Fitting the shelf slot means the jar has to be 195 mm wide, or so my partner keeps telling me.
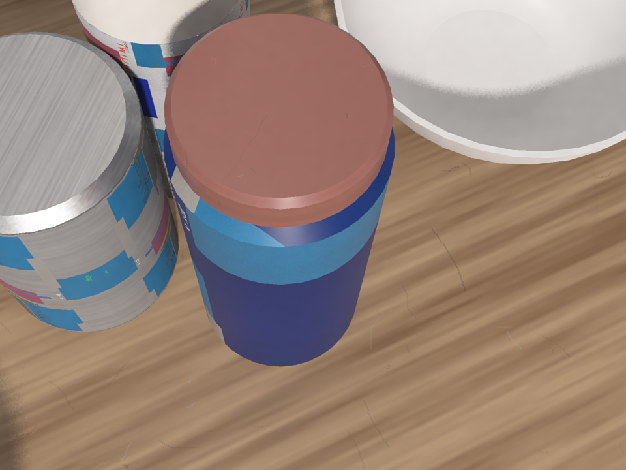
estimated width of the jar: 58 mm.
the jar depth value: 199 mm.
